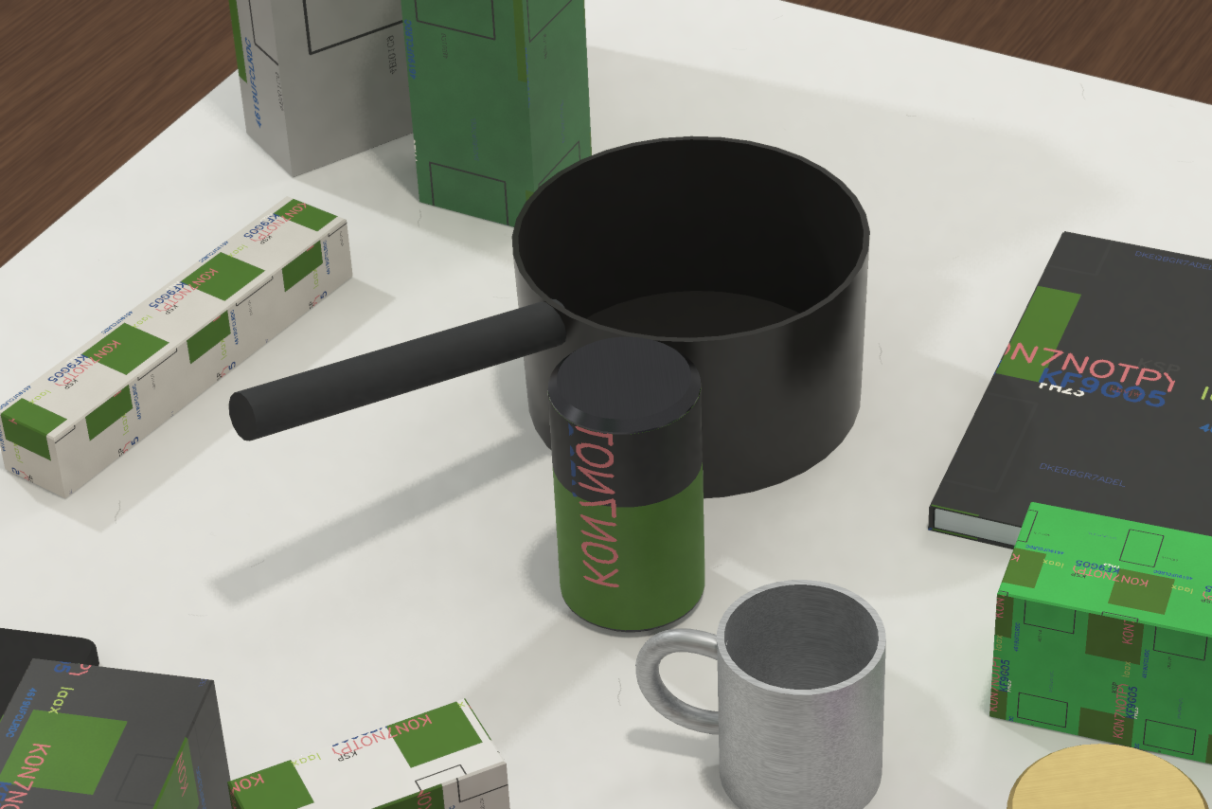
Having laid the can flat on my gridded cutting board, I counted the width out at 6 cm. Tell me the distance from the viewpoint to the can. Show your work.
Physical size ≈ 6.0 cm, as given
Opposite edges: (554, 486), (702, 482)
Size in the image = sqrt((702 - 554)^2 + (486 - 482)^2) = 148 px
Focal length ≈ 2900 px
Depth = focal length * physical size / size in the image = 2900 * 6.0 / 148 = 117.6 cm
